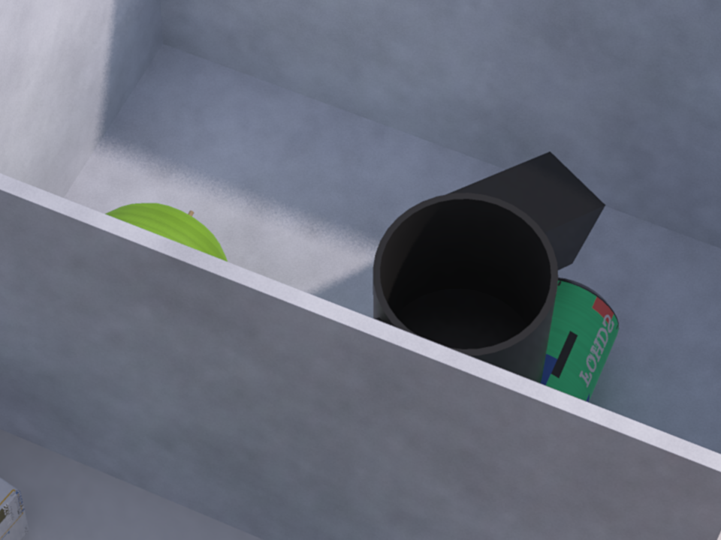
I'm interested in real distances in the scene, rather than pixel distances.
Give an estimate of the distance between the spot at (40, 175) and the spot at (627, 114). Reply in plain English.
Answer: The straight-line distance between the spot at (40, 175) and the spot at (627, 114) is 29.8 centimetres.
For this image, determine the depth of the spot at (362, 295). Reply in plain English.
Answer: Along the camera's viewing axis, the spot at (362, 295) is 100.4 centimetres out.
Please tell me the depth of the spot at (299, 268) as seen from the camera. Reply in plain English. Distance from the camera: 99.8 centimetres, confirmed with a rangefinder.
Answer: The depth of the spot at (299, 268) is 99.8 centimetres.
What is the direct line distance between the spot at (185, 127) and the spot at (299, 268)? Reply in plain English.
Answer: Measured in 3D, the distance from the spot at (185, 127) to the spot at (299, 268) is 10.9 centimetres.
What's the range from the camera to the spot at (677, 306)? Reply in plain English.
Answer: The range from the camera to the spot at (677, 306) is 99.5 centimetres.
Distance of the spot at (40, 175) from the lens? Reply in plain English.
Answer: The spot at (40, 175) has a depth from the camera of 97.3 centimetres.
